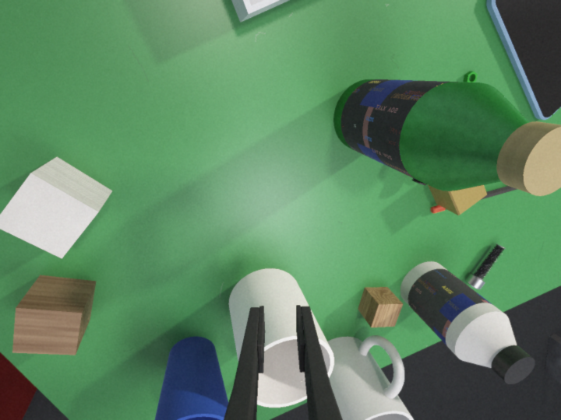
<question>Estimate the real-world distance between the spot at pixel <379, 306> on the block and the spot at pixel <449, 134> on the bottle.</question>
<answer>22 centimeters.</answer>
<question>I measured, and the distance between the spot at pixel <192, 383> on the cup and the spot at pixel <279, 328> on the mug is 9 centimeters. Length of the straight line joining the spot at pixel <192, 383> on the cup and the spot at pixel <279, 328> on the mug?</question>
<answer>9 centimeters.</answer>
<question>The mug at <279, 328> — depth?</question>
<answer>23 centimeters.</answer>
